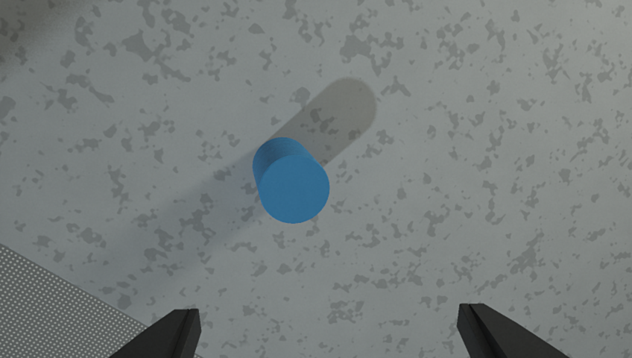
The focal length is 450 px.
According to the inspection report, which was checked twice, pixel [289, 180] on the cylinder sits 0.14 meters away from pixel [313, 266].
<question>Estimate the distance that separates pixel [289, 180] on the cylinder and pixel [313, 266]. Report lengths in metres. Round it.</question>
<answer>0.14</answer>
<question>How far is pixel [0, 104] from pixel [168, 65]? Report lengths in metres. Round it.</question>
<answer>0.13</answer>
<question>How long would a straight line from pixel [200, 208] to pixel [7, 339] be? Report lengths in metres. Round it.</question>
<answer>1.45</answer>
